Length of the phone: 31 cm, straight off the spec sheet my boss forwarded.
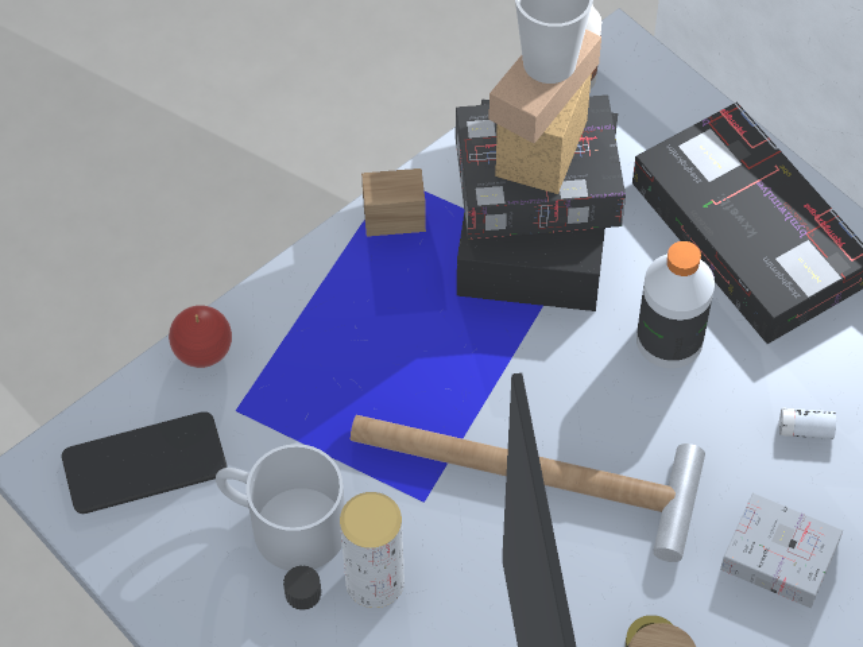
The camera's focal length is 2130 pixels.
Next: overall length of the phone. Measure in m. 0.31 meters
